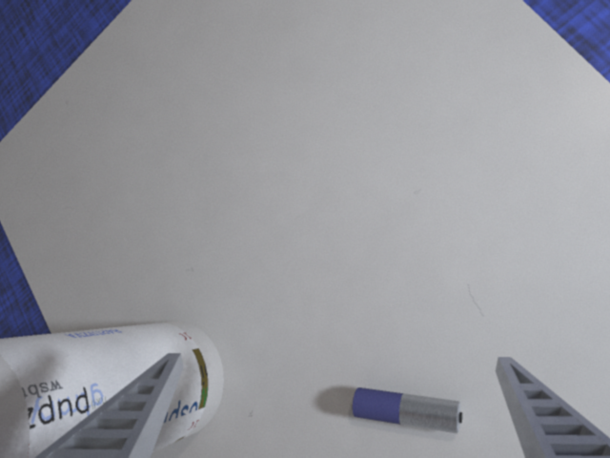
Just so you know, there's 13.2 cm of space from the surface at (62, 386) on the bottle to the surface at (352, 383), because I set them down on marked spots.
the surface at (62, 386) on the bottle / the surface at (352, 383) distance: 13.2 cm
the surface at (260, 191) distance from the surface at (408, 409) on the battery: 14.3 cm
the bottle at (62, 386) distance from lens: 19.1 cm
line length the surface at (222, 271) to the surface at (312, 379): 8.2 cm
